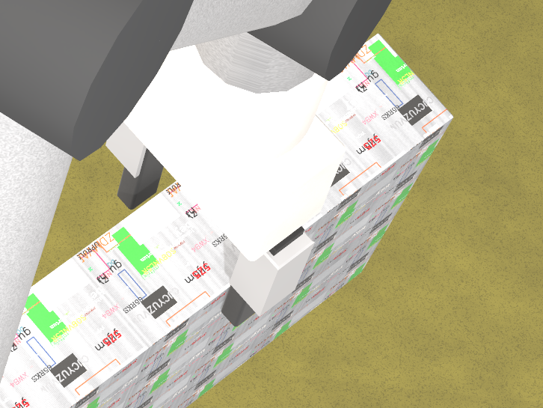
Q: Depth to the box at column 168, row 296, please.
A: about 52.3in
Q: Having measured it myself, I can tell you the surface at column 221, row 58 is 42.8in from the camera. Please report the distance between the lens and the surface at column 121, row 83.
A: about 32.6in
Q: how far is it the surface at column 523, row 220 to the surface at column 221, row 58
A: about 73.5in
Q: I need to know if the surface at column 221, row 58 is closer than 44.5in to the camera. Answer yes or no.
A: yes
